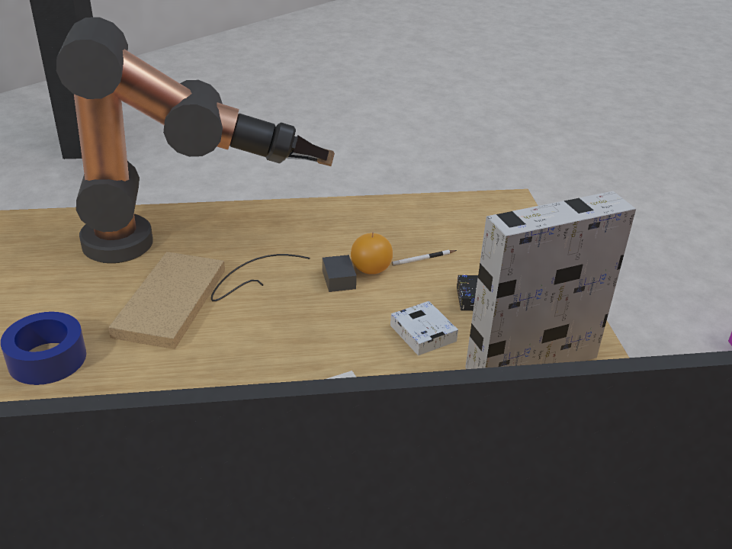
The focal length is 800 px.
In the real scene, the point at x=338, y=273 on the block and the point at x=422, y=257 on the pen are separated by 177mm, point to point.
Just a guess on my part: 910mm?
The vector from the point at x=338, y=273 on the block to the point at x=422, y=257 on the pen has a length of 177mm.
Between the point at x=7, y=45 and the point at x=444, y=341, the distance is 3022mm.
